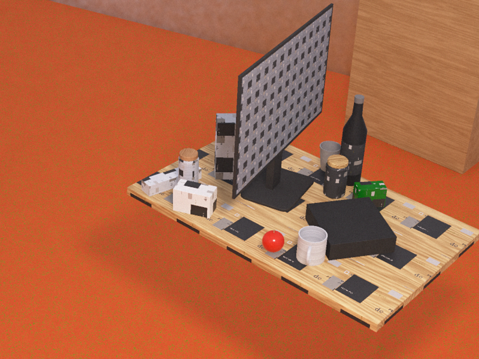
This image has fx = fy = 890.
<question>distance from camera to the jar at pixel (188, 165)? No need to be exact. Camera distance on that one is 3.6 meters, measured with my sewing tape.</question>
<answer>3.6 meters</answer>
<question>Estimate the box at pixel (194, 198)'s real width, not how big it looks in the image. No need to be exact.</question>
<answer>Approximately 0.2 meters</answer>
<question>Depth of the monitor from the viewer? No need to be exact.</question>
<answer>Approximately 3.5 meters</answer>
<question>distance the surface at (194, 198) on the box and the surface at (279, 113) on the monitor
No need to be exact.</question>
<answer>Approximately 0.5 meters</answer>
